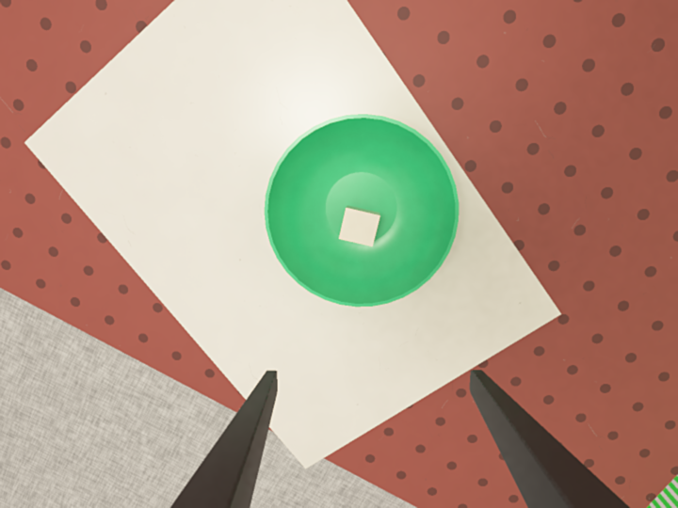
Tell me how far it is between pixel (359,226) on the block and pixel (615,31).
26.7 centimeters
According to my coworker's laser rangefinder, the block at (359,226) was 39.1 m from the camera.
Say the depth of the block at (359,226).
Roughly 39.1 centimeters. The 39.1 m figure must have the wrong number or unit.
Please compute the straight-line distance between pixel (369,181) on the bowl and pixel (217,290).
18.7 centimeters
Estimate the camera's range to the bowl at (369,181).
39.8 centimeters
